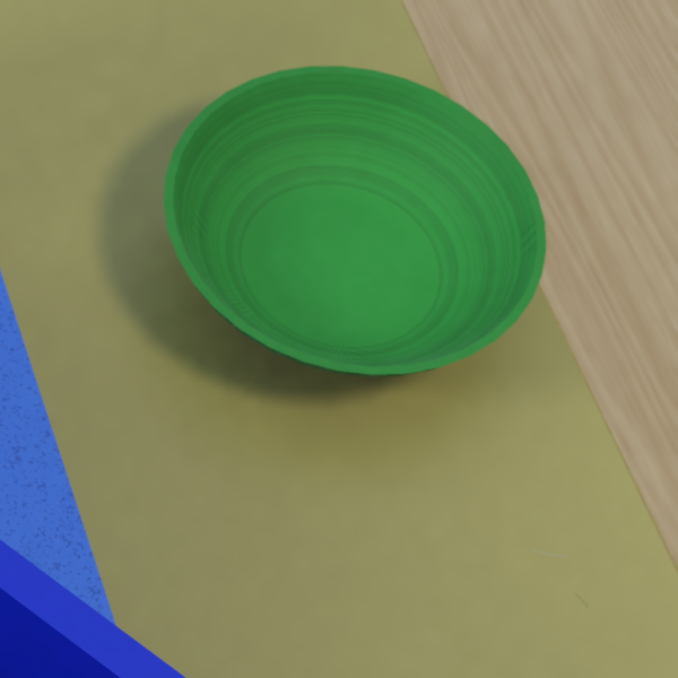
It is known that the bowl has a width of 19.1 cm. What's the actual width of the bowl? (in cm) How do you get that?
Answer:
True span = 19.1 cm, as given
No estimate is needed, so the answer is 19.1 cm.
